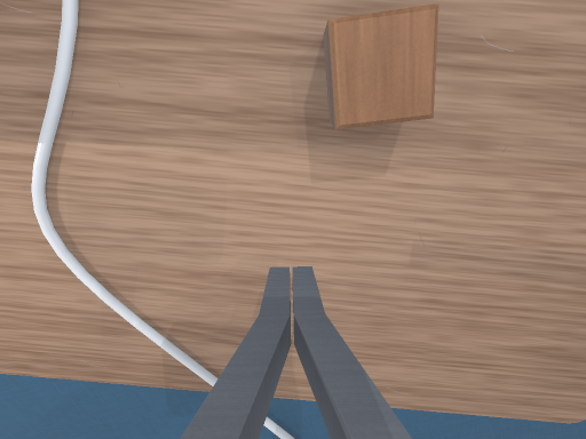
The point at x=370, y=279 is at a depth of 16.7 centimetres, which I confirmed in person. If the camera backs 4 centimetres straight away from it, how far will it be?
That would be 20.7 centimetres.

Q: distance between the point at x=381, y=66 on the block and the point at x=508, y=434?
Straight line: 24.9 centimetres.

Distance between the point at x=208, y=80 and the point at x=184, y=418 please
I get 21.5 centimetres.

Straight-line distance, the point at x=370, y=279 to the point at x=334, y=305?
It comes to 2.5 centimetres.

